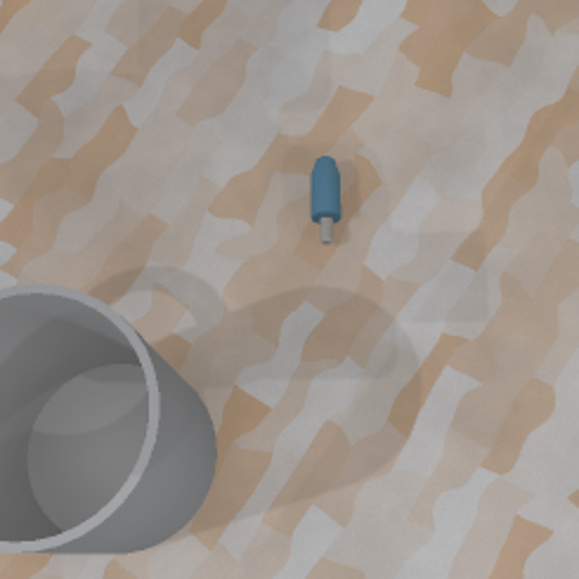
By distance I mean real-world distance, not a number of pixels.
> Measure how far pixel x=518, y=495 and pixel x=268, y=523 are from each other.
3.9 inches
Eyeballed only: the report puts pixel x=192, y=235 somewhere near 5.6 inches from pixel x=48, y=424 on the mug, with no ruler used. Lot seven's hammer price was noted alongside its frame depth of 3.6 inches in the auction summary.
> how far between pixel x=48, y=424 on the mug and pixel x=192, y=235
3.9 inches
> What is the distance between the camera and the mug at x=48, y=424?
12 inches
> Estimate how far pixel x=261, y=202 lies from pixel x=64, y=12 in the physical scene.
5.3 inches
